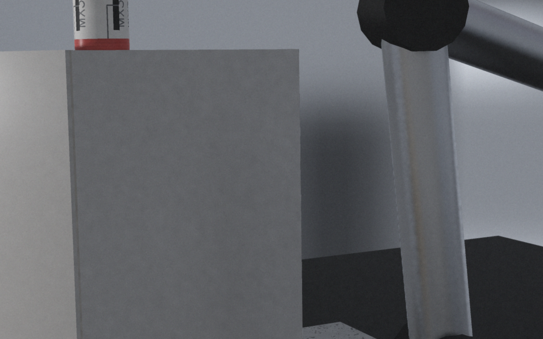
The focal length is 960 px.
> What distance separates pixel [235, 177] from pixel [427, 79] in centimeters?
38 cm
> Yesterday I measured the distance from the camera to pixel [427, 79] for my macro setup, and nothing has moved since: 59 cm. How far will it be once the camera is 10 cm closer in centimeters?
49 cm
